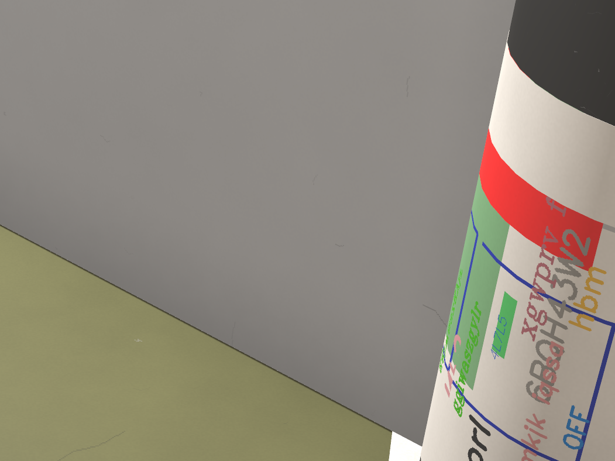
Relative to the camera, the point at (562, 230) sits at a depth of 328 millimetres.
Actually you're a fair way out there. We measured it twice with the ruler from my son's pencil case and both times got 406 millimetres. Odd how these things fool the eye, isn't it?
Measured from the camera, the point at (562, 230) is 406 millimetres away.
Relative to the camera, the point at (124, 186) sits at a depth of 633 millimetres.
